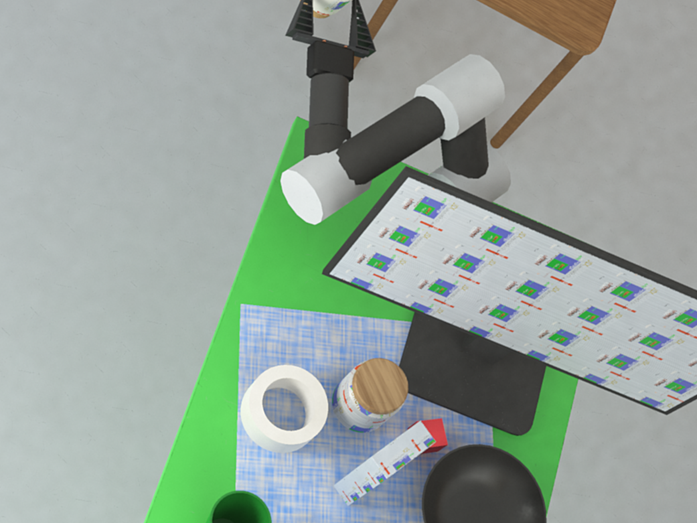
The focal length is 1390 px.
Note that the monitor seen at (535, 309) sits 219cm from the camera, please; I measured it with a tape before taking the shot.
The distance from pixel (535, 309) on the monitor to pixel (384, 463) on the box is 34cm.
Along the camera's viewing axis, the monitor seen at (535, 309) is 219cm out.
